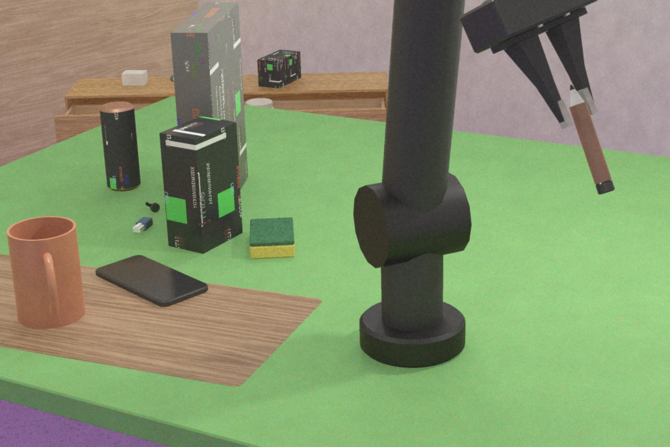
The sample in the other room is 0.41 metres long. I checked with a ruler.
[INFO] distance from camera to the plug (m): 1.8
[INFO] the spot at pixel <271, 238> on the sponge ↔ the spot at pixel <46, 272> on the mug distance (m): 0.35
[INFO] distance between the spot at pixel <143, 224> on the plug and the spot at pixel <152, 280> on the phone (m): 0.21
